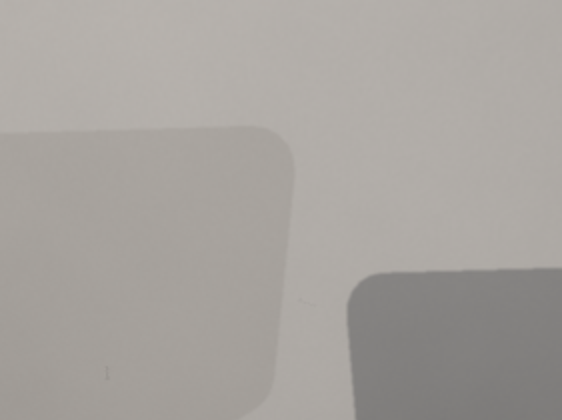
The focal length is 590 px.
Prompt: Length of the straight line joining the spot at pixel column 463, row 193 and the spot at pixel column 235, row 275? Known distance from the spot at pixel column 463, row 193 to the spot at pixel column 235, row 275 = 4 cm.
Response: 4 cm

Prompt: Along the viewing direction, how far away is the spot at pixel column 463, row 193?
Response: about 10.4 cm

